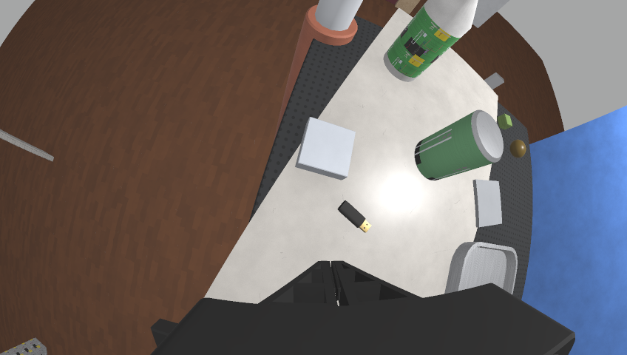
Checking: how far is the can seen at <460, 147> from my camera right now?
roughly 234 mm
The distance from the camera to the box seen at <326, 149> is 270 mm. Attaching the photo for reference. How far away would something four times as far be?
1080 mm
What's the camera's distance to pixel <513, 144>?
roughly 387 mm
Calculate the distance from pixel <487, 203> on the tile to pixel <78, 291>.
roughly 1797 mm
